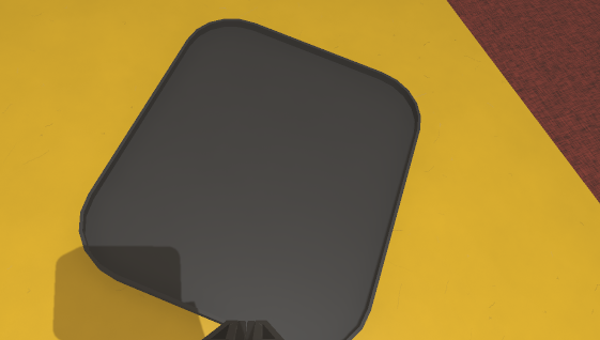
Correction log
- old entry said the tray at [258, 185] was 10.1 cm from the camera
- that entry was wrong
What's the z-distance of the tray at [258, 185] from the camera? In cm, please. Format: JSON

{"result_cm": 40.6}

